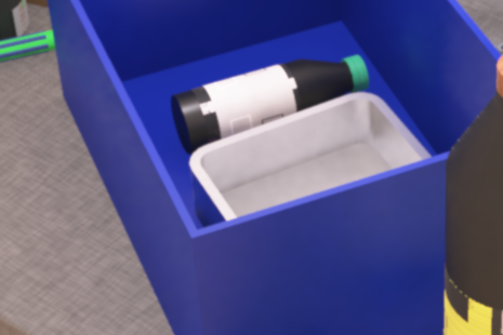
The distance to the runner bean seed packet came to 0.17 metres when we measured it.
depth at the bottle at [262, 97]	1.4 metres
